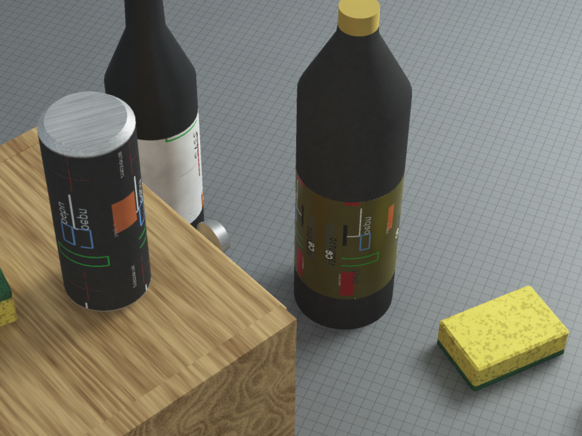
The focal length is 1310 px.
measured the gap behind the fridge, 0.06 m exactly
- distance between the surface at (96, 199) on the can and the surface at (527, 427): 0.49 m
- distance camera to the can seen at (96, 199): 0.71 m
